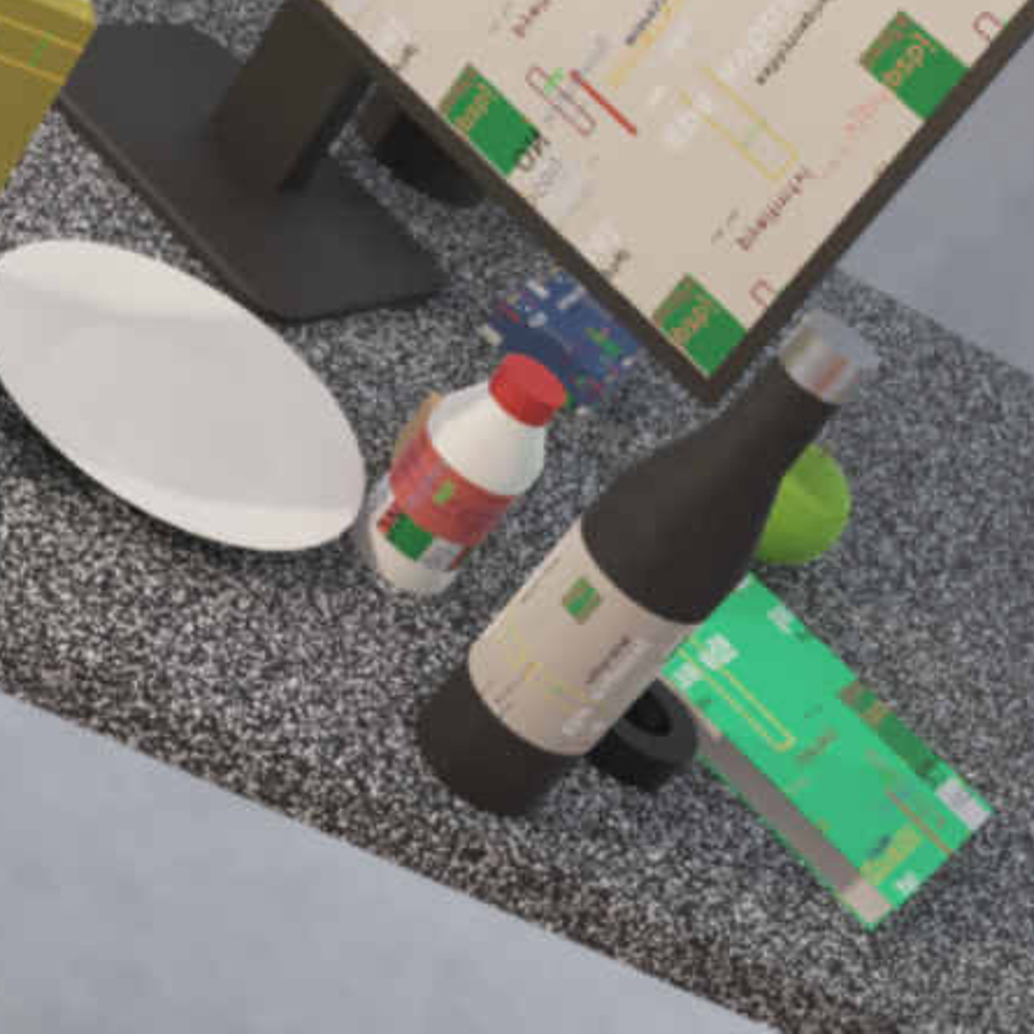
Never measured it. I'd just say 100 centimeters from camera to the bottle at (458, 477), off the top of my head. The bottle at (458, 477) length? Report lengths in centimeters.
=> 11.2
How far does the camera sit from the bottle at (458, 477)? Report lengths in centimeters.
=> 94.6
